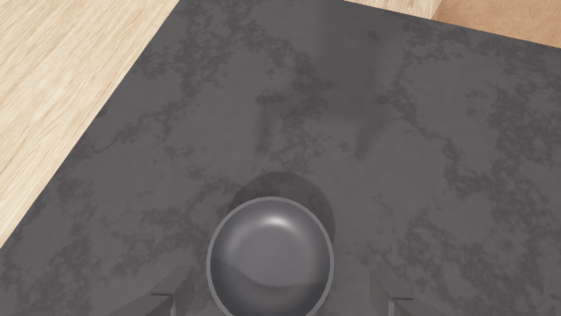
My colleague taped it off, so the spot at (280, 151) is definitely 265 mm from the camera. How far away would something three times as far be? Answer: 795 mm.
